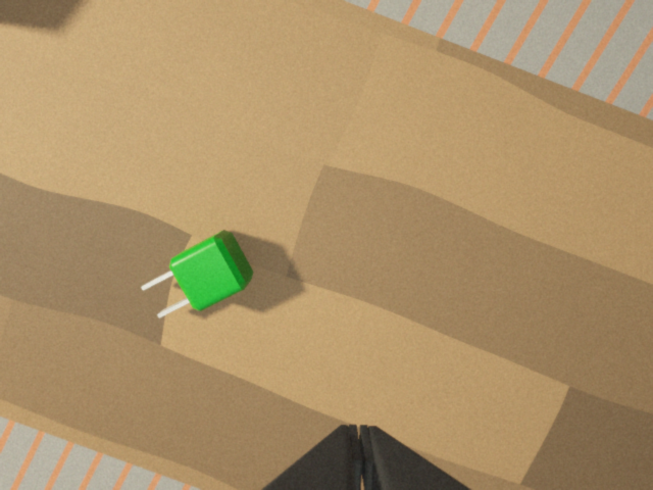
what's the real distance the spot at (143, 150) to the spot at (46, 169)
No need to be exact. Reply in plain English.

Roughly 4 cm.

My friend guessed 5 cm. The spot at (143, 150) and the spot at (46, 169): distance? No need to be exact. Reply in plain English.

Close to 4 cm.

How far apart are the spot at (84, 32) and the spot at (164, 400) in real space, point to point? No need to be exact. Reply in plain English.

It's about 16 cm.

